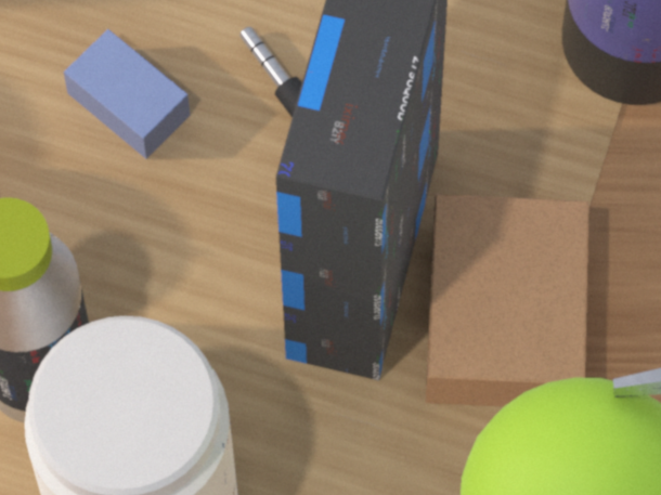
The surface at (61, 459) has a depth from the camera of 1088mm.
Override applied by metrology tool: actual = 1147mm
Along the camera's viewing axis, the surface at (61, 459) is 1147mm out.
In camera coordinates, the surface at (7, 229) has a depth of 1172mm.
